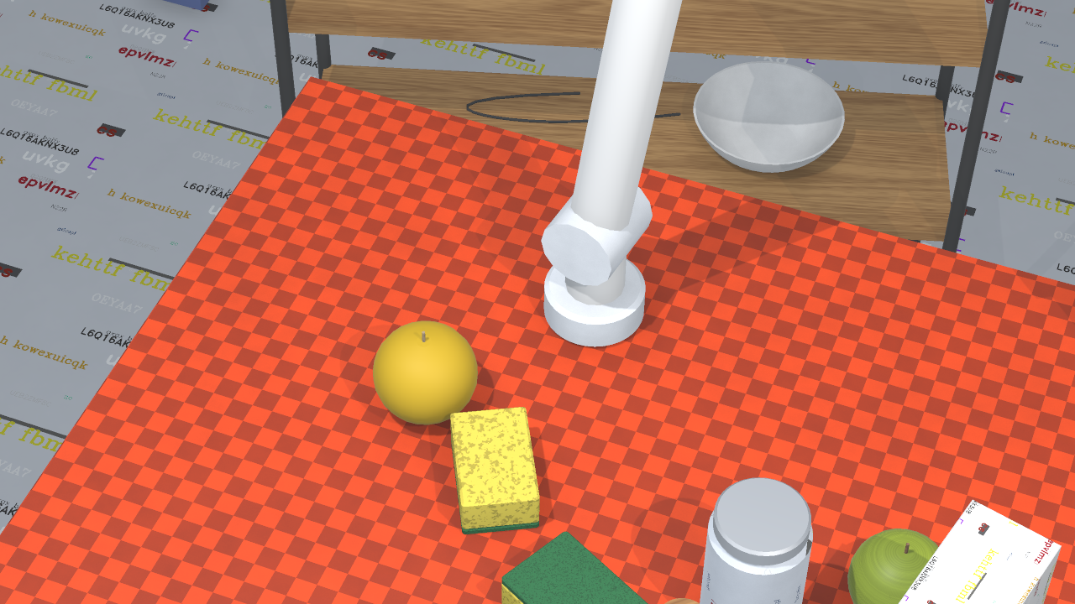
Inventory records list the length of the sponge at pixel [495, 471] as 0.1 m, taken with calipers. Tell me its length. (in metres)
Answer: 0.1
